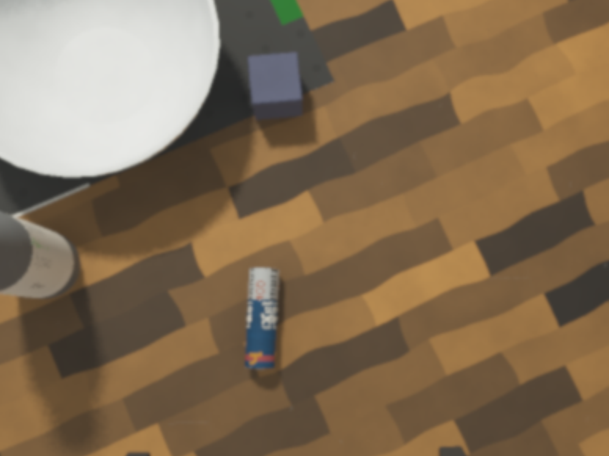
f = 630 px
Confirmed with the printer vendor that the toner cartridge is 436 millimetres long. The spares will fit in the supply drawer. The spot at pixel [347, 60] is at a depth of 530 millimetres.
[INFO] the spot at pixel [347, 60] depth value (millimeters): 530
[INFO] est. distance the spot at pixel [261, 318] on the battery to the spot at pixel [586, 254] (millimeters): 268
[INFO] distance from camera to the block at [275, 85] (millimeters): 486
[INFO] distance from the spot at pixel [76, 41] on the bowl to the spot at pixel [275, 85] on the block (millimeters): 172
